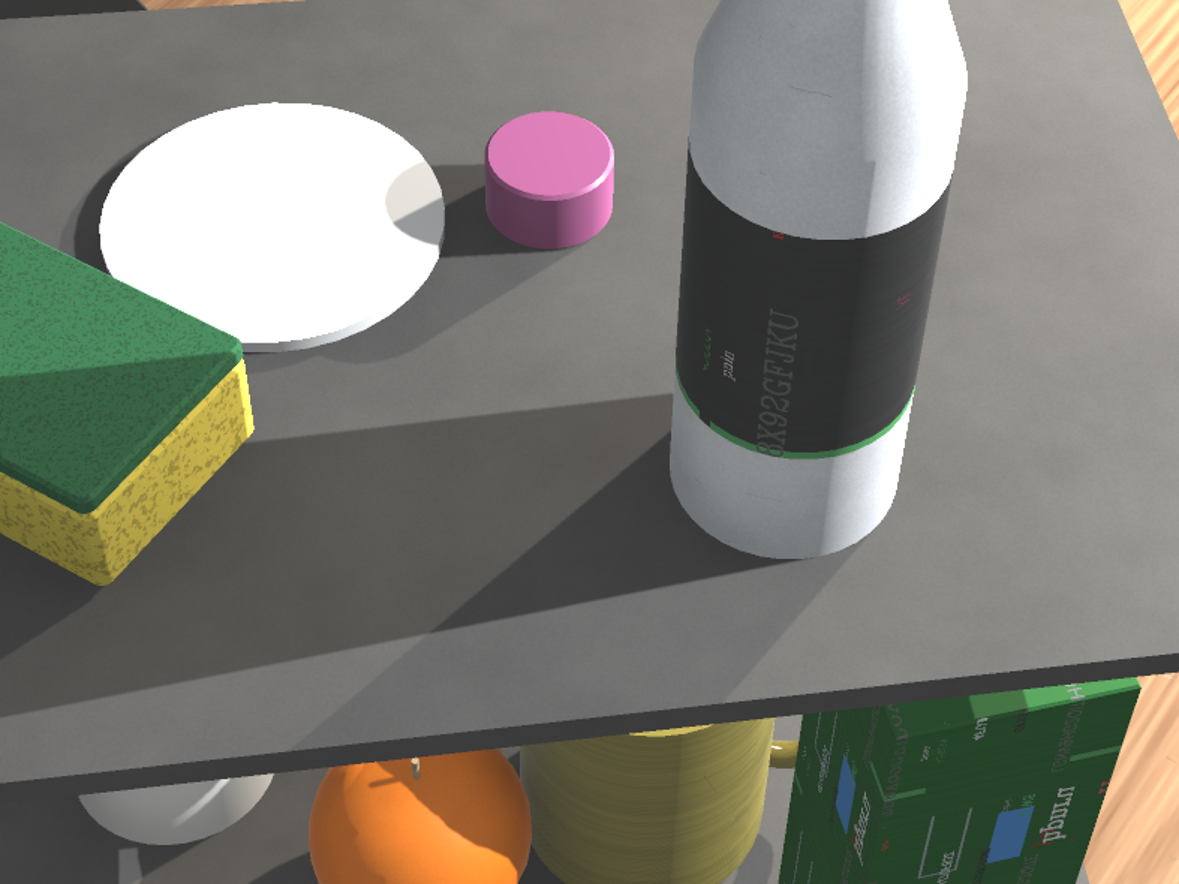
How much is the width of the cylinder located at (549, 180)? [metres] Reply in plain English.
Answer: Probably around 0.04 m.
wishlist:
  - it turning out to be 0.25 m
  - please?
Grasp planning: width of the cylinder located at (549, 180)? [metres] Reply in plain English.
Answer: 0.04 m
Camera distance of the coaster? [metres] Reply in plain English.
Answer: 0.65 m.
